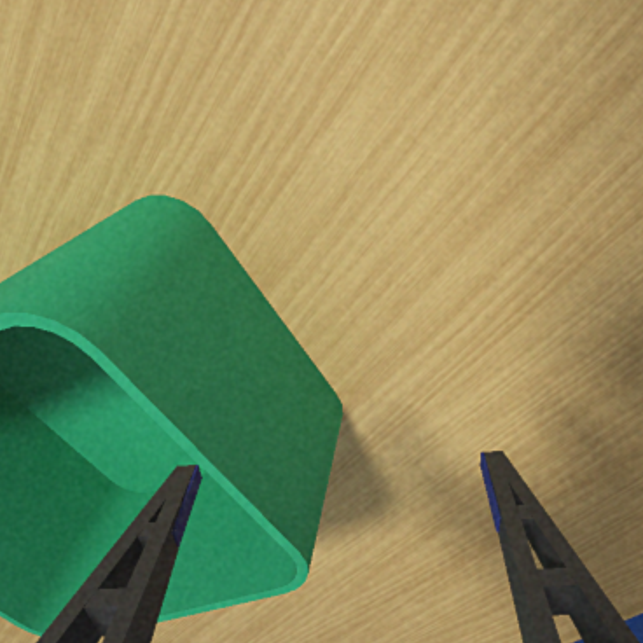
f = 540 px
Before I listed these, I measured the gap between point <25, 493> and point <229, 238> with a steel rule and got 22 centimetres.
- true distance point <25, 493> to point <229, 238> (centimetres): 22
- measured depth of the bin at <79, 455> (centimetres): 41
